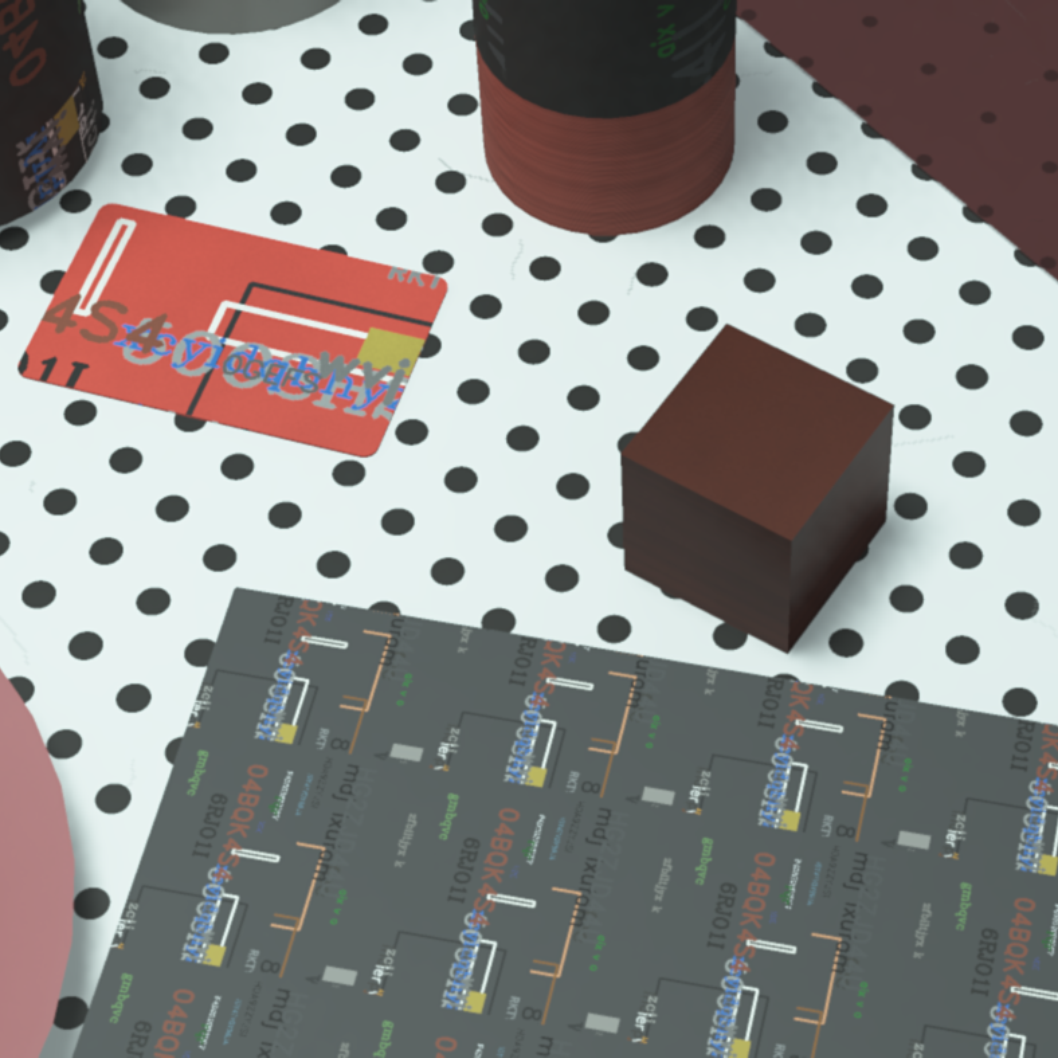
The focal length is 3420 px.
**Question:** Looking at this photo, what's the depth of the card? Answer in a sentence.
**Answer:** The camera is 0.78m from the card.

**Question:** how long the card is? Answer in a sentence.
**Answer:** It's 0.086m long.

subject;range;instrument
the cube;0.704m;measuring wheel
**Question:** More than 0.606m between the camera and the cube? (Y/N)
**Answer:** Y

